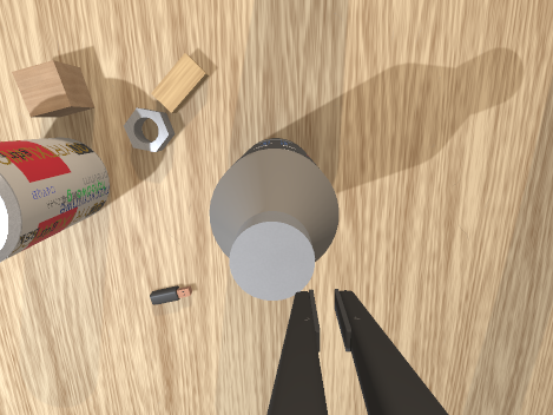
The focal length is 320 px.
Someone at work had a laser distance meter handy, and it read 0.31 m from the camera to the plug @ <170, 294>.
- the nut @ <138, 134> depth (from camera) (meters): 0.271
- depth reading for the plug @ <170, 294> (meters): 0.31
